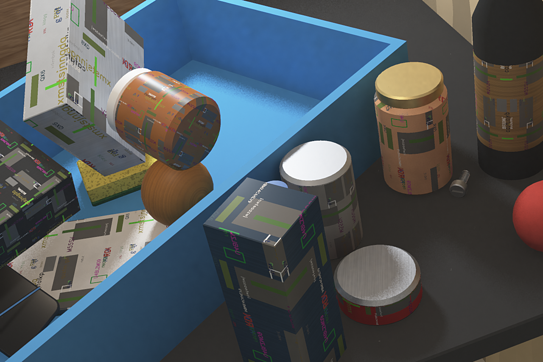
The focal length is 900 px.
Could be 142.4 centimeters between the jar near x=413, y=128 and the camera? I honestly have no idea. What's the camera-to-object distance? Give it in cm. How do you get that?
Actual size ≈ 7.7 cm
Edges: (378, 131), (449, 126)
Size in pixels = sqrt((449 - 378)^2 + (131 - 126)^2) = 71 px
Distance = focal length * actual size / size in pixels = 900 * 7.7 / 71 = 97.6 cm
